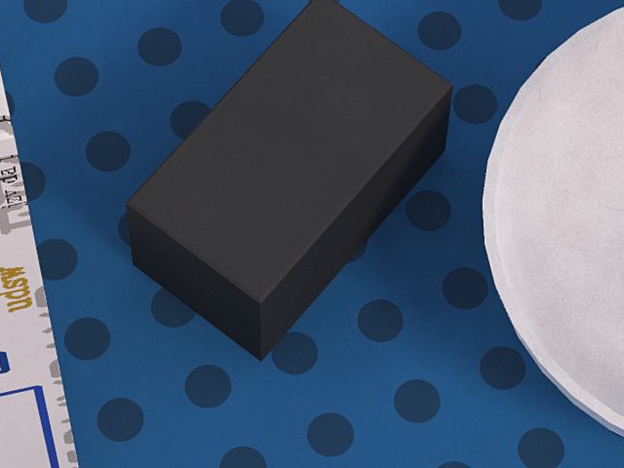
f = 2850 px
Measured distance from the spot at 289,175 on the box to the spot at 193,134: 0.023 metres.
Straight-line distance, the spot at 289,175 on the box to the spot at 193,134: 0.023 metres.
